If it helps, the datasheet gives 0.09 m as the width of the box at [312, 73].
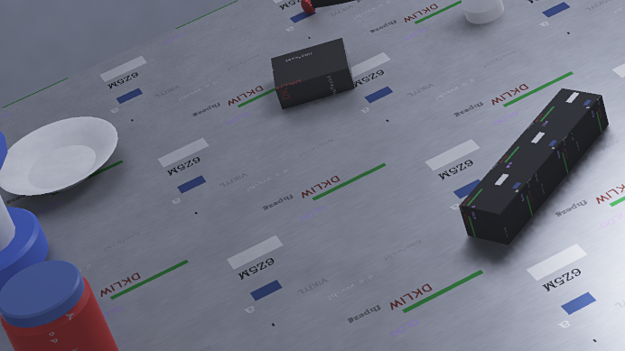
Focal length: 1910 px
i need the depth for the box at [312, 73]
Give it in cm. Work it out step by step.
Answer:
Actual size ≈ 9.0 cm (your figure)
Endpoints: (275, 84), (348, 63)
Size in the image = sqrt((348 - 275)^2 + (84 - 63)^2) = 76 px
Distance = focal length * actual size / size in the image = 1910 * 9.0 / 76 = 226.2 cm
